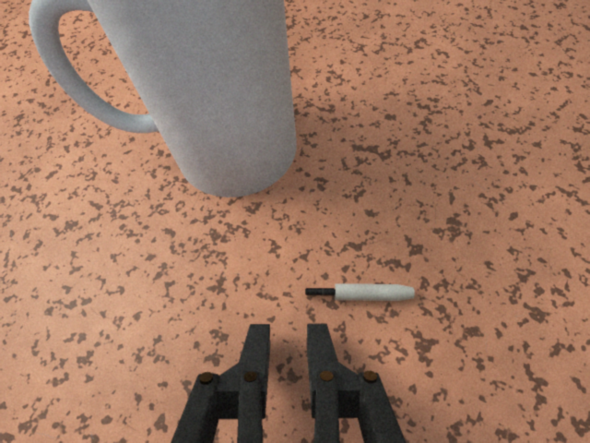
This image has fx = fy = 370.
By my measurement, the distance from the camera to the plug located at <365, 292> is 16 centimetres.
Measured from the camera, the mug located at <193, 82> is 13.2 centimetres away.
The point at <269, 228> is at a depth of 18.7 centimetres.
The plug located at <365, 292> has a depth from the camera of 16 centimetres.
